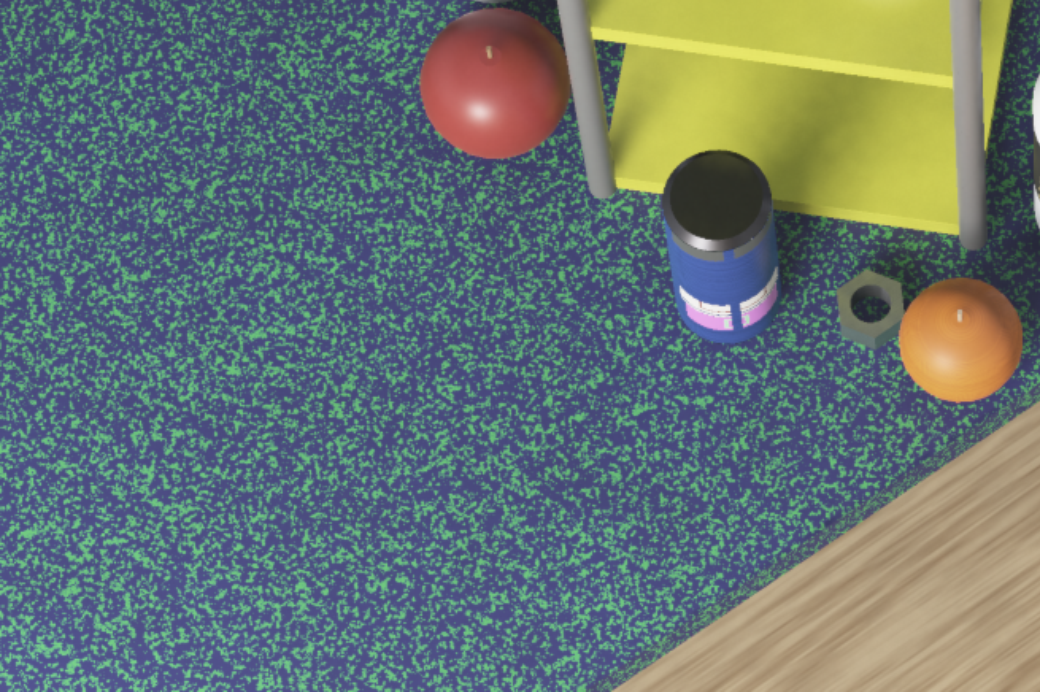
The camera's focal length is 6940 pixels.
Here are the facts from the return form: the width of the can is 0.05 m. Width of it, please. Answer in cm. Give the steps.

Real span: about 5.0 cm (as stated)
No estimate is needed, so the answer is 5.0 cm.
